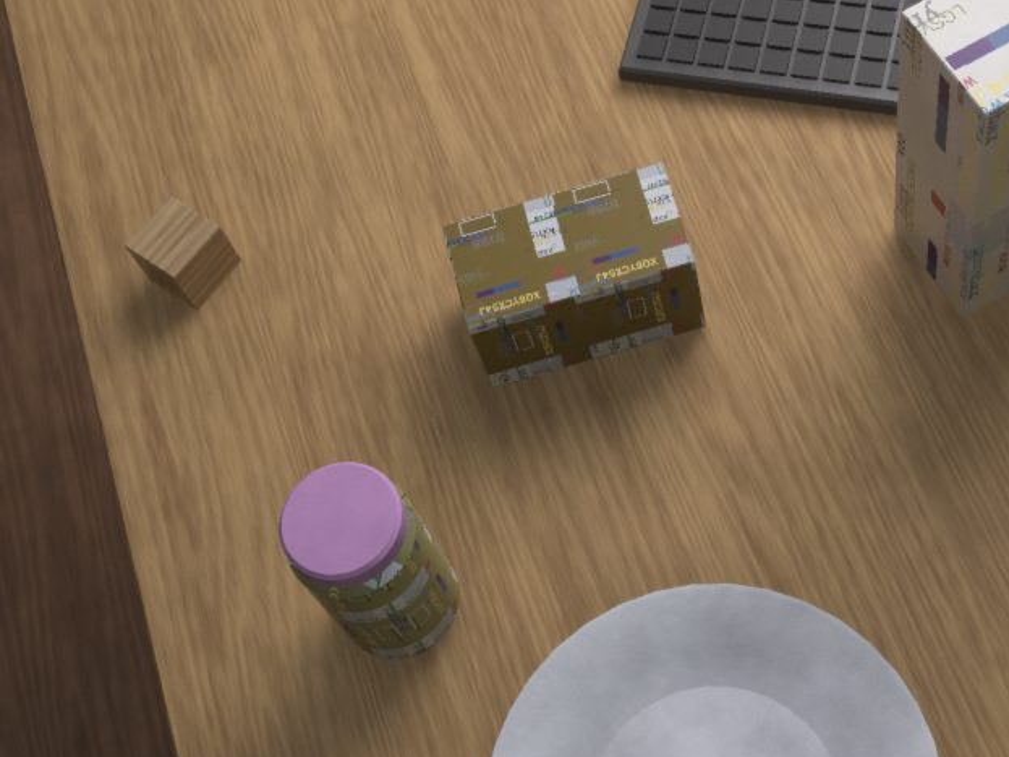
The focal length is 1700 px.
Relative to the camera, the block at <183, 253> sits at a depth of 0.97 meters.
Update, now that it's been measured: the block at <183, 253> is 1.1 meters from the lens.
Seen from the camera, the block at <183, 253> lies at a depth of 1.1 meters.
